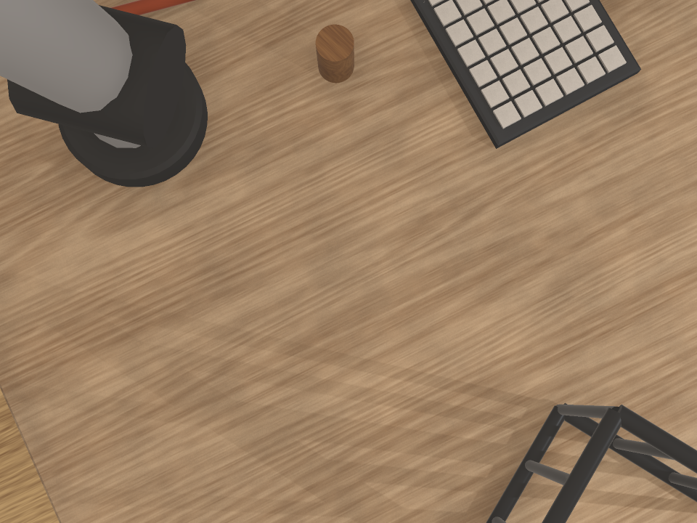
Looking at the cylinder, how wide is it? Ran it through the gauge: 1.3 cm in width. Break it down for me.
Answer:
Physical span = 1.3 cm (given)
So the width is 1.3 cm.
